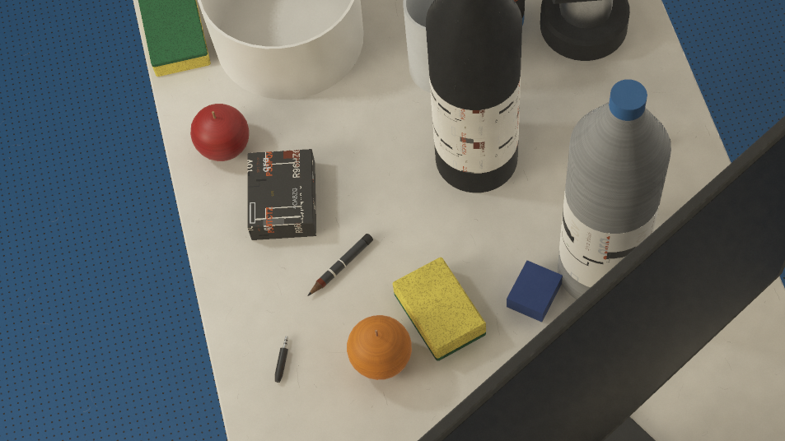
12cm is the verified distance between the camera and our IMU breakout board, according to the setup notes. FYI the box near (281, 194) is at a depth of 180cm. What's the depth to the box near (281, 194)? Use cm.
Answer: 180cm
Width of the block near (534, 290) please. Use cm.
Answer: About 5cm
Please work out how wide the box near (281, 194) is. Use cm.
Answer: About 9cm
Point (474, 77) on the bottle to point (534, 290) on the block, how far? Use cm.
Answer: About 31cm
